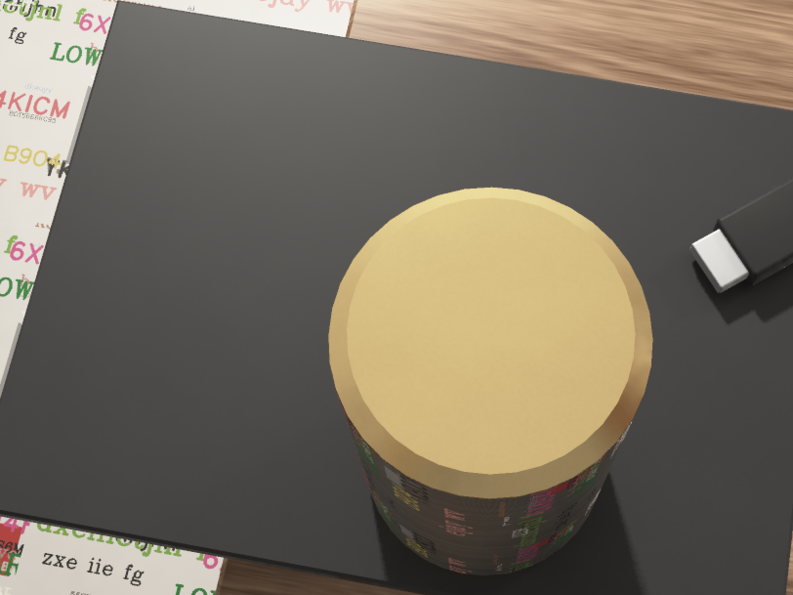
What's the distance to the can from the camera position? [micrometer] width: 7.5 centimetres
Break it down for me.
True size = 7.5 cm, as given
Opposite edges: (333, 308), (622, 441)
Apparent size = sqrt((622 - 333)^2 + (441 - 308)^2) = 318 px
Focal length: about 1450 px
Depth = focal length * true size / apparent size = 1450 * 7.5 / 318 = 34.2 cm
